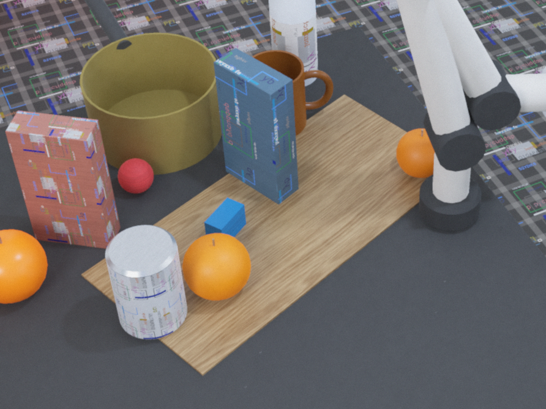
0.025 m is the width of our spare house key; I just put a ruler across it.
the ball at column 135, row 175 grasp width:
0.04 m.
